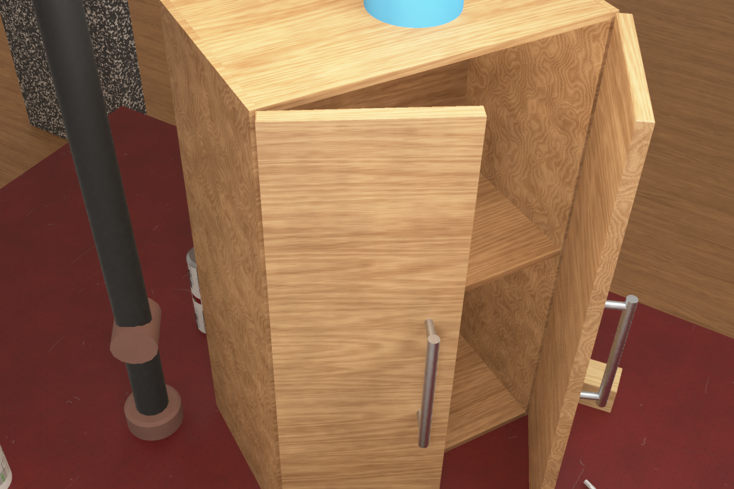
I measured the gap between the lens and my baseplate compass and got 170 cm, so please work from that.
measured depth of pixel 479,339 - 123 cm.
